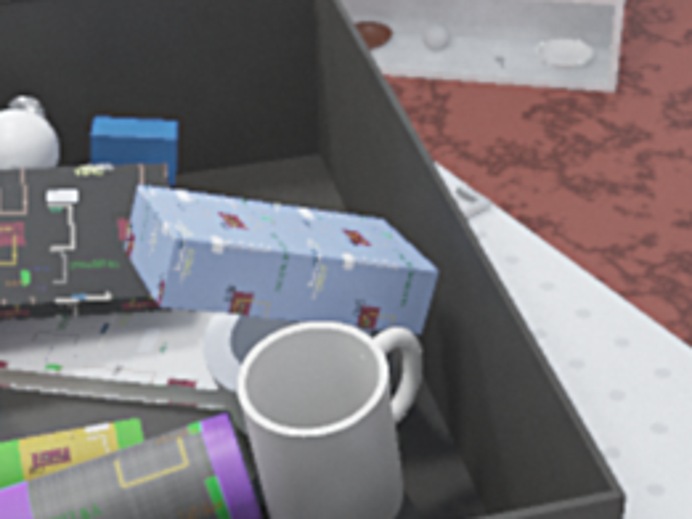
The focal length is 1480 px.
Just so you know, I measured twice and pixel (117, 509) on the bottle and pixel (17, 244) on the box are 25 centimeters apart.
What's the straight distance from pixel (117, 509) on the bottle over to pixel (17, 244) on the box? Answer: 25 centimeters.
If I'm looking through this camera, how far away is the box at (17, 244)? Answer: 90.8 centimeters.
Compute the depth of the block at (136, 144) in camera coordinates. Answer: 96.1 centimeters.
